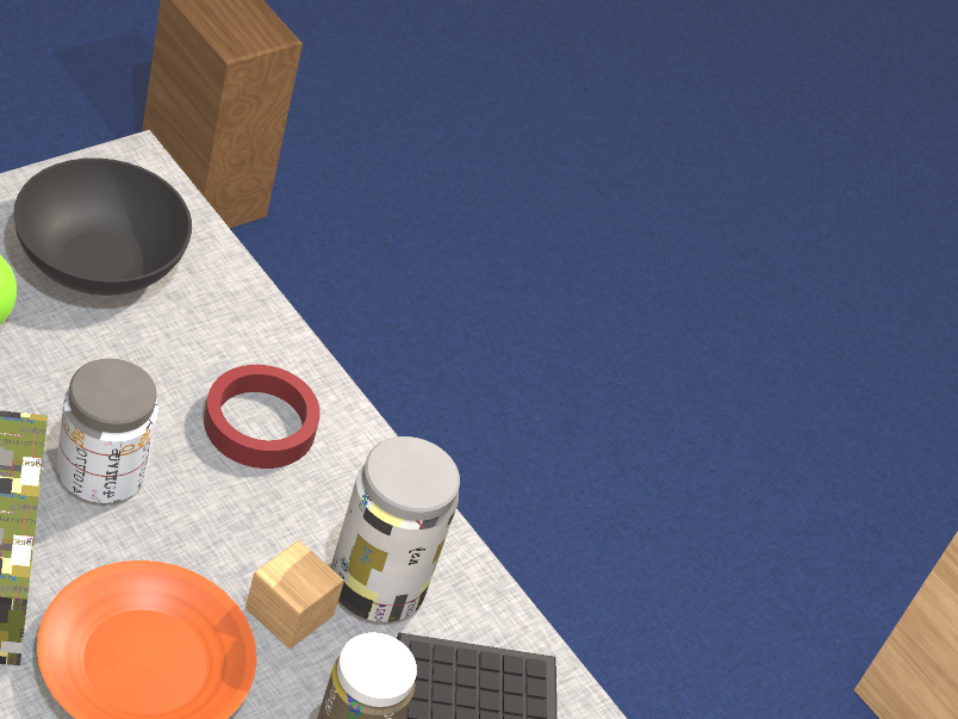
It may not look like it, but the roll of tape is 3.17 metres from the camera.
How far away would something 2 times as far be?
6.34 metres.

